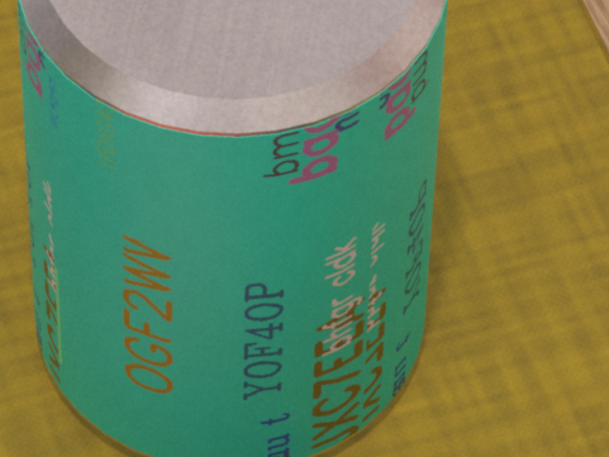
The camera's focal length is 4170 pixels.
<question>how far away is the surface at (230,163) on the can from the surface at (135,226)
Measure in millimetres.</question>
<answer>28</answer>
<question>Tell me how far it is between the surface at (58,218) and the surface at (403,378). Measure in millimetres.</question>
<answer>83</answer>
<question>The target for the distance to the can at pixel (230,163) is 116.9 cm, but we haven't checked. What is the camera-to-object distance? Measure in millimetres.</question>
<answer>696</answer>
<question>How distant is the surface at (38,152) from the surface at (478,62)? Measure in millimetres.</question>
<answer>136</answer>
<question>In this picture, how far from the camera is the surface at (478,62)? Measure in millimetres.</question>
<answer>836</answer>
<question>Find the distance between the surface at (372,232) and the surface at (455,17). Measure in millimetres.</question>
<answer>124</answer>
